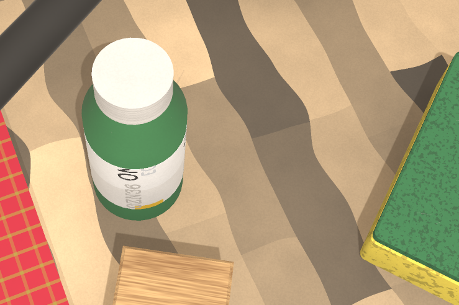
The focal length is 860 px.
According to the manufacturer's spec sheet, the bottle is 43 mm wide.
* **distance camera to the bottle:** 346 mm
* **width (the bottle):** 43 mm
